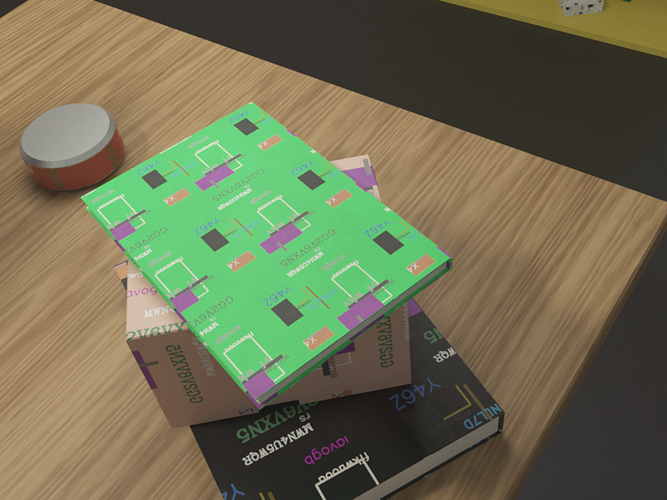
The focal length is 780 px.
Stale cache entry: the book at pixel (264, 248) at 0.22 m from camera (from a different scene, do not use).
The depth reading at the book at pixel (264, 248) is 0.43 m.
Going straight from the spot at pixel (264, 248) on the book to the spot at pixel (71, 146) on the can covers 0.31 m.
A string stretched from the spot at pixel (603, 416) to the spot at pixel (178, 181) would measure 0.87 m.
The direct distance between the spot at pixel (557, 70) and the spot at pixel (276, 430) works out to 1.4 m.
